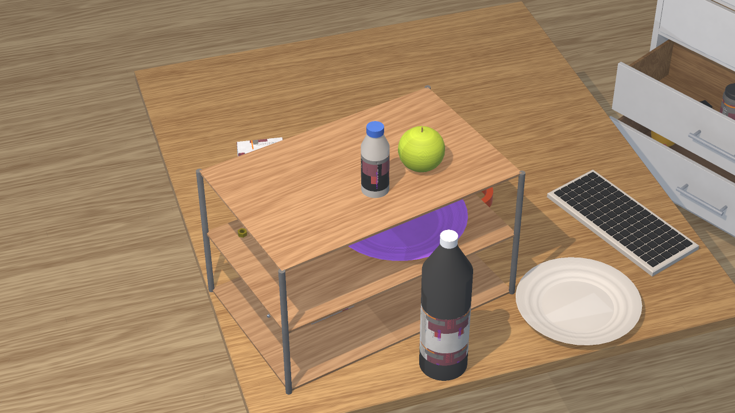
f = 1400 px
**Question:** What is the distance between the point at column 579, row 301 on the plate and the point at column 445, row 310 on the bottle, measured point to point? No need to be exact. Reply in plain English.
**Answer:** The distance is about 0.4 metres.

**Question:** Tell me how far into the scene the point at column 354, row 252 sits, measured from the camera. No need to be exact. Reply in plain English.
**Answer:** 2.6 metres.

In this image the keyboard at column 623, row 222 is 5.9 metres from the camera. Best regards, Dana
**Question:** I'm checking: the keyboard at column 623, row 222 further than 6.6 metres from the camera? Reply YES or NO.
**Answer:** NO

